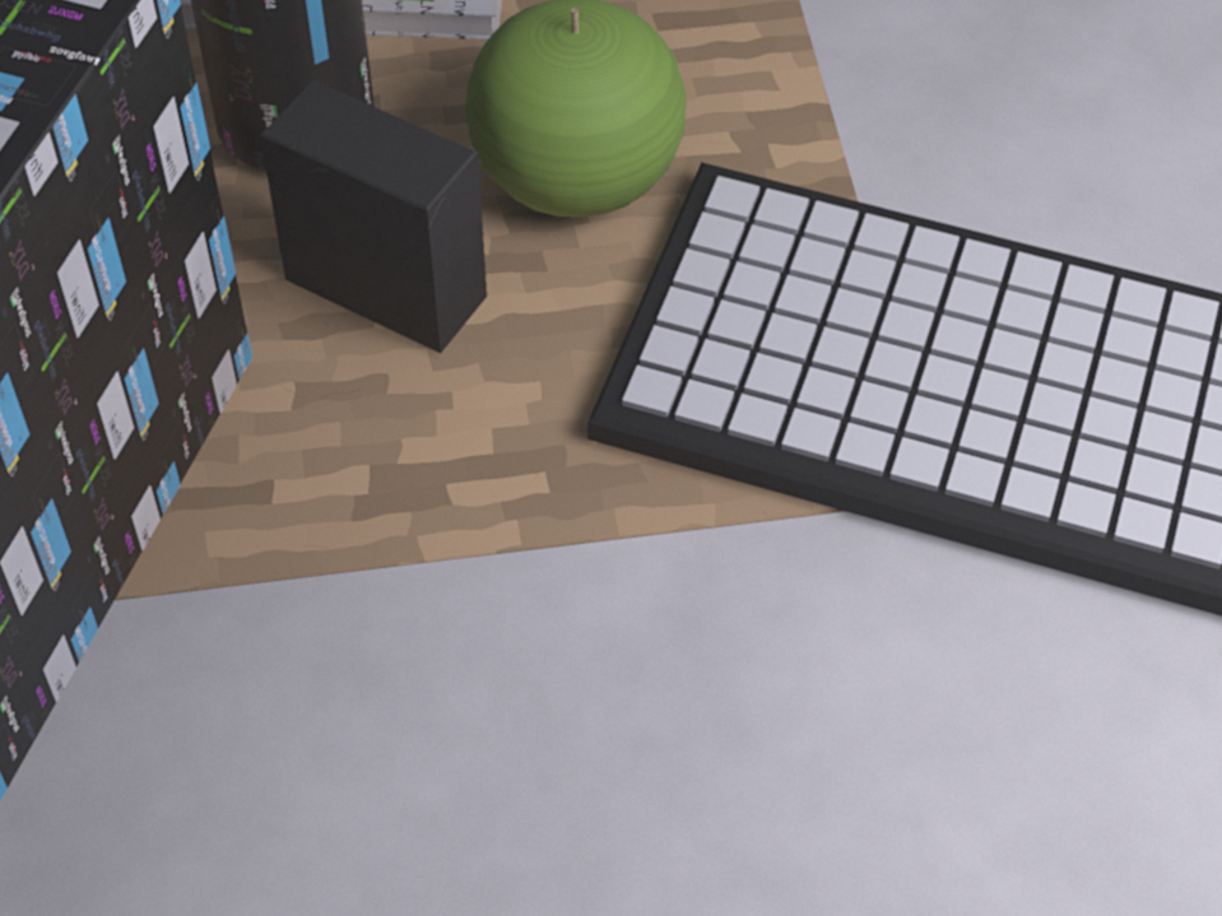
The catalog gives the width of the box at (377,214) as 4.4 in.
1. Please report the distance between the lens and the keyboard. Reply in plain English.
The camera is 38.6 in from the keyboard.
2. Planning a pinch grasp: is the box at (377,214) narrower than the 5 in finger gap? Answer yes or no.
yes
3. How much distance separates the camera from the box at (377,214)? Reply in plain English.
38.1 in.
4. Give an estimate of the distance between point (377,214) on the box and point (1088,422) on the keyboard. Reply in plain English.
I get 13.1 in.
